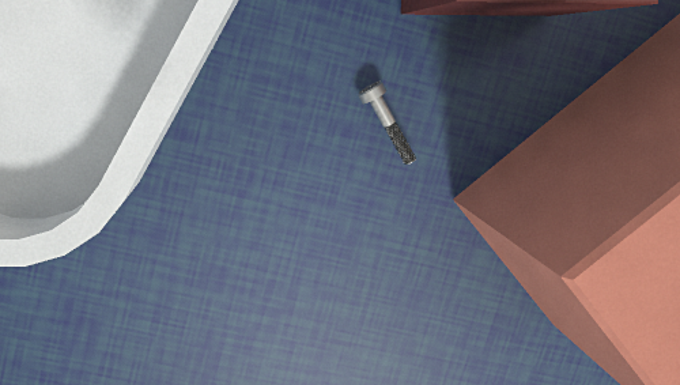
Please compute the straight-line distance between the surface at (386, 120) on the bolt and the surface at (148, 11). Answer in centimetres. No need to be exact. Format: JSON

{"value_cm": 7}

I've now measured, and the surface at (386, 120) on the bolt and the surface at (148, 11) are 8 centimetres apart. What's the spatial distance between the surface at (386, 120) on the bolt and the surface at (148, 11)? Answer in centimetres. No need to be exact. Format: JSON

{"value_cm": 8}

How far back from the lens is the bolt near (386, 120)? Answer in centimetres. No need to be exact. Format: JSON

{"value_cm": 18}

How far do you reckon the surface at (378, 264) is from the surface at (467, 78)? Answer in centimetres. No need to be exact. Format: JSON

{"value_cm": 7}

